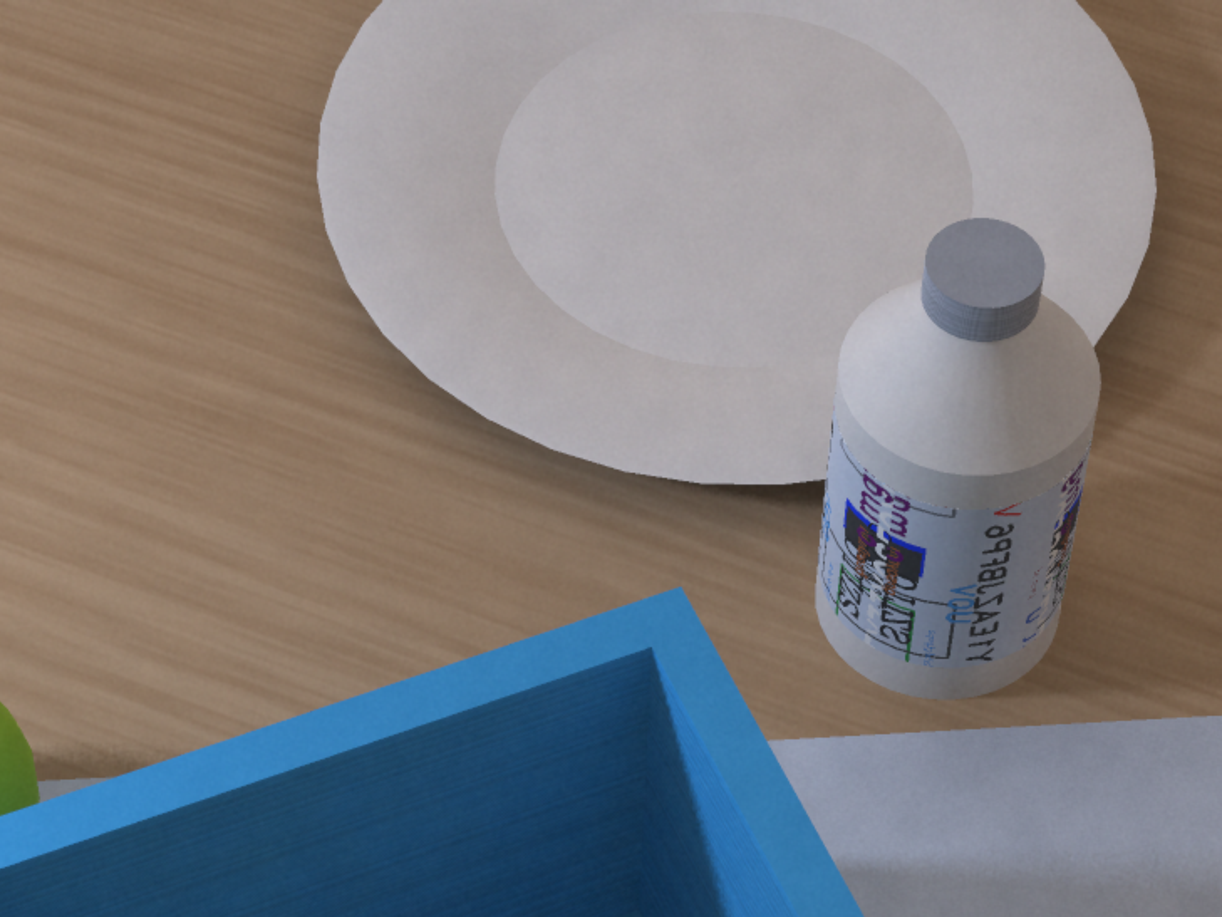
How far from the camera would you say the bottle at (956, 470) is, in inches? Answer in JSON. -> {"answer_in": 42}
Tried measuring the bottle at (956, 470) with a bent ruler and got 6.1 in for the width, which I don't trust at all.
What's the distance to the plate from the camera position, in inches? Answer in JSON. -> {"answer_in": 49.1}
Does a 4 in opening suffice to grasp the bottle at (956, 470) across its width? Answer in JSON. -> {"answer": true}
